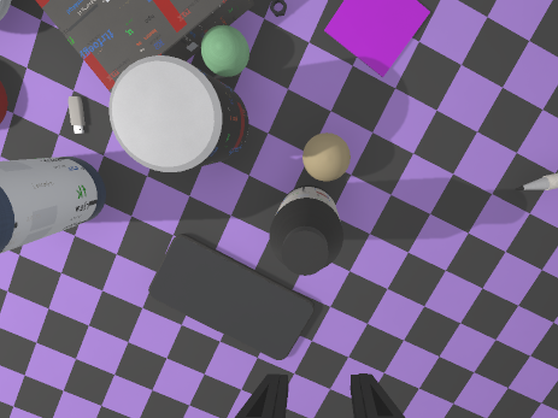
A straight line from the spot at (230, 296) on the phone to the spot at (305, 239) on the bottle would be 18 cm long.
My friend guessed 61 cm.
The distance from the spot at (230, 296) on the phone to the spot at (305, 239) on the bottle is 18 cm.
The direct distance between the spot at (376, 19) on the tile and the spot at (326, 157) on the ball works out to 13 cm.
